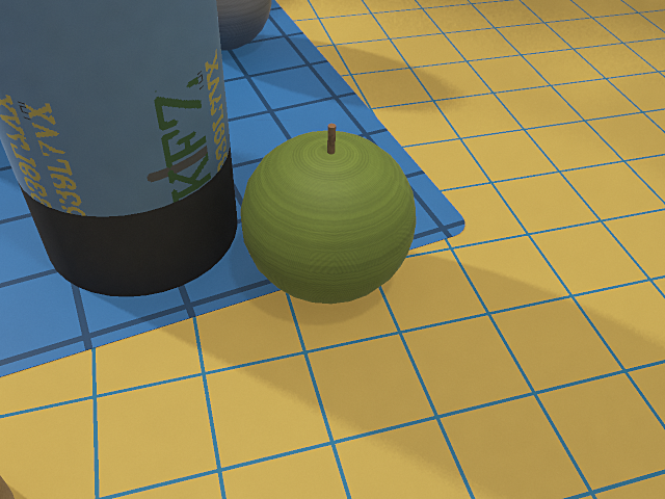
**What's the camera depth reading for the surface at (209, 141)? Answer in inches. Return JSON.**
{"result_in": 8.3}

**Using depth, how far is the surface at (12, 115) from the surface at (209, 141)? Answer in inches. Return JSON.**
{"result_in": 2.3}

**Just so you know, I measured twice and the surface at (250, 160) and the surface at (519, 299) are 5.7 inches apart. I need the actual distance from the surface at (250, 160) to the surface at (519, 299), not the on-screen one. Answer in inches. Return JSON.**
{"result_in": 5.7}

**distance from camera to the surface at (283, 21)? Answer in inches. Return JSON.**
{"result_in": 16.6}

